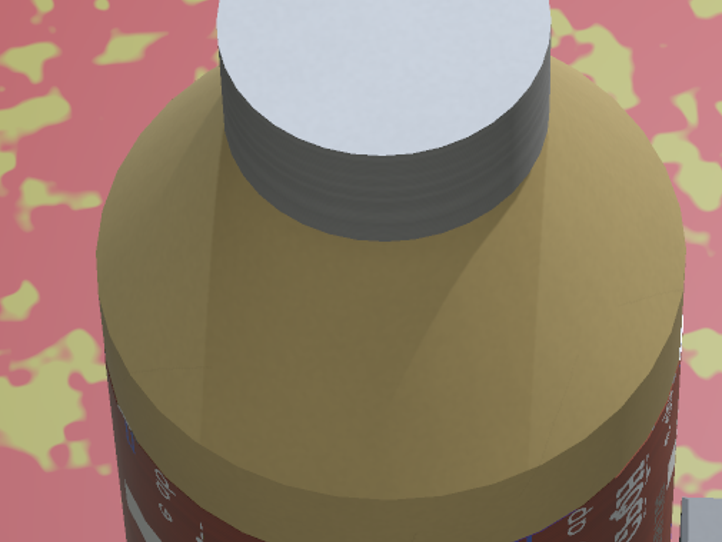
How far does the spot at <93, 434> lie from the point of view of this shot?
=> I'd say 552 mm.
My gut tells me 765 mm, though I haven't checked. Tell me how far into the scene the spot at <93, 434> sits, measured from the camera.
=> Looks like 552 mm.
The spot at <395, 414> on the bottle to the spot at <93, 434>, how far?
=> 110 mm
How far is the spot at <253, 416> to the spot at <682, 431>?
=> They're about 110 mm apart.
